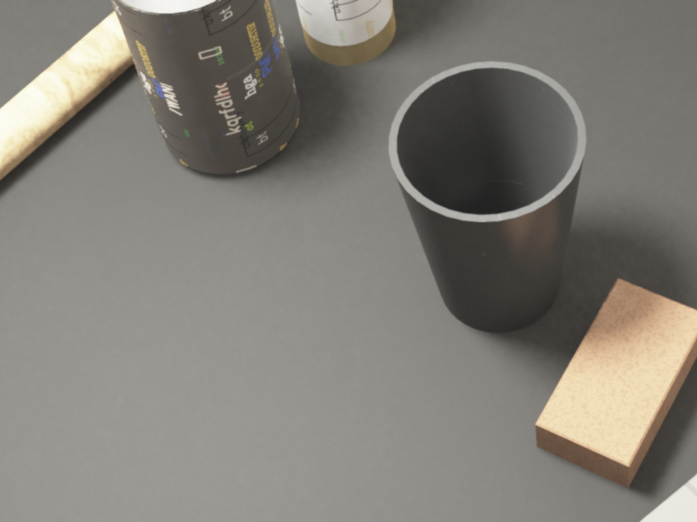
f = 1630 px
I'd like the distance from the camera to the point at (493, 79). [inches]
Roughly 25.1 inches from the viewpoint.
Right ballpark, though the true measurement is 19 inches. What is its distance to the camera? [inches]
Based on your figure, 19 inches.
